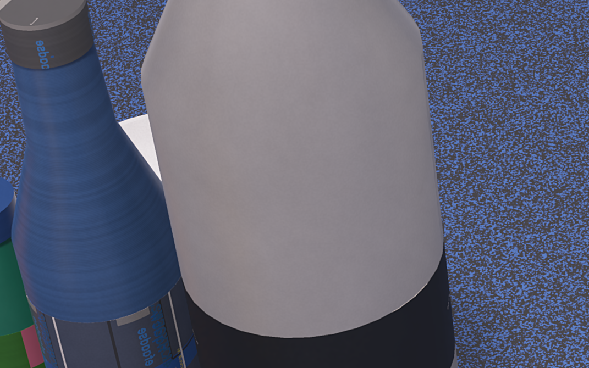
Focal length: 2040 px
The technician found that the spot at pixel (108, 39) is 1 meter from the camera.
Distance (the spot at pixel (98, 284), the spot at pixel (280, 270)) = 0.1 meters
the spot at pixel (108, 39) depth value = 1 meter
